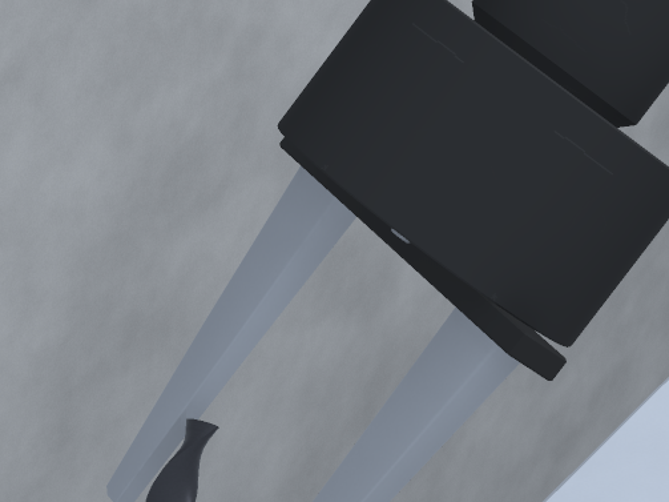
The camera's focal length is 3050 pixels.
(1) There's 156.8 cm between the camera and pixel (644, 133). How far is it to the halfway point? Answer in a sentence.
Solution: It works out to 78.4 cm.
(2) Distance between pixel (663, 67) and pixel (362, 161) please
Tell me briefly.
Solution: 7 cm
